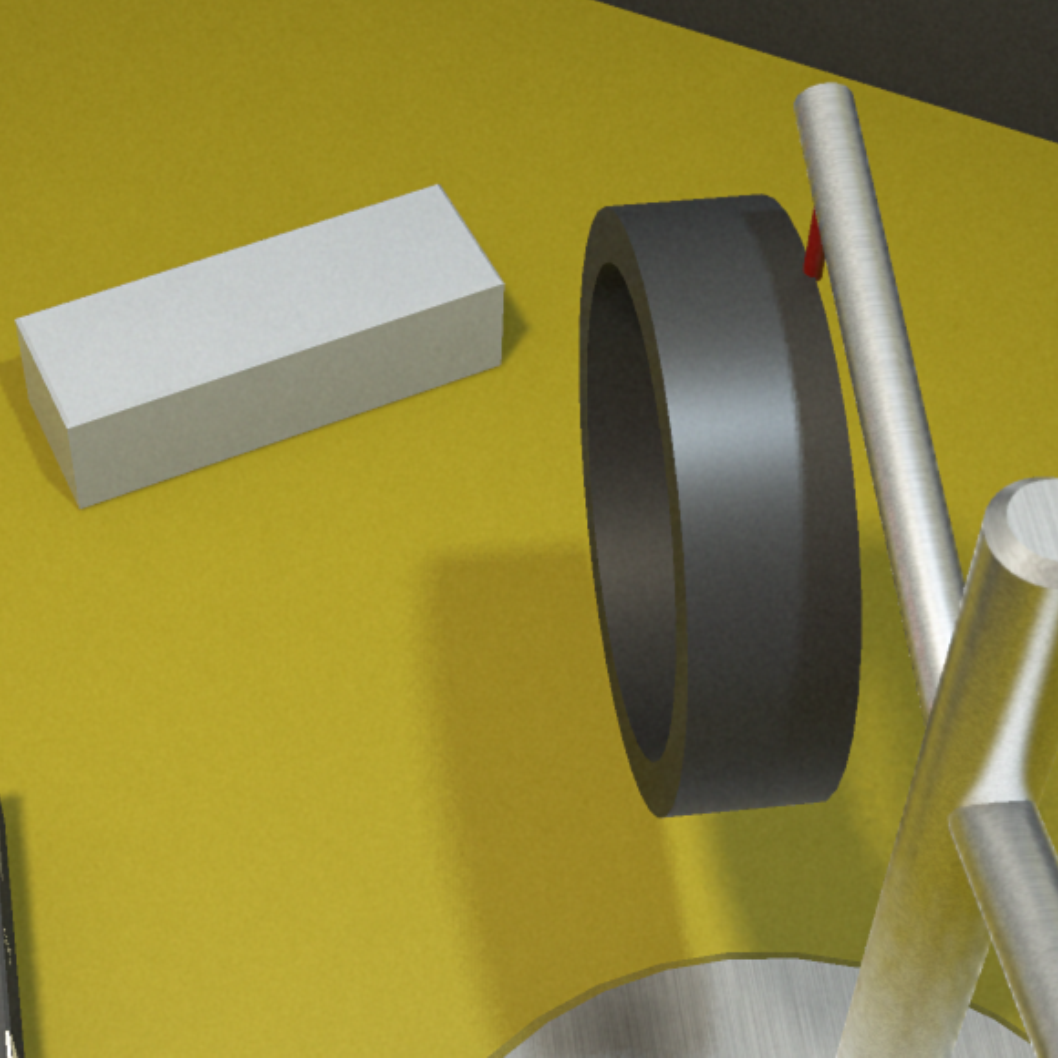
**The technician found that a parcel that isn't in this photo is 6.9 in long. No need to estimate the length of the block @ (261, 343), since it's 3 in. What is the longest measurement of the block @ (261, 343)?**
3 in

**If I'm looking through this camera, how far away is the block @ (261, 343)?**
16 in

